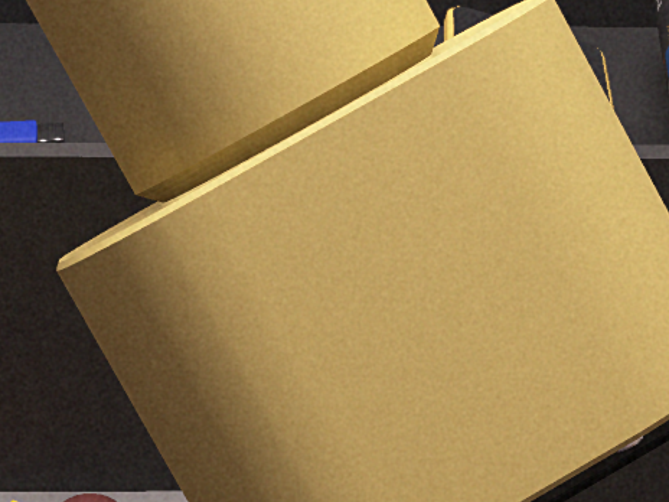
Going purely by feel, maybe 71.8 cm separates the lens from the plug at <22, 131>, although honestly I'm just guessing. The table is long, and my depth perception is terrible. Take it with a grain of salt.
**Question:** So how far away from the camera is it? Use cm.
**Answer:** 99.2

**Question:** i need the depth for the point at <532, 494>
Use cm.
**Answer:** 30.1

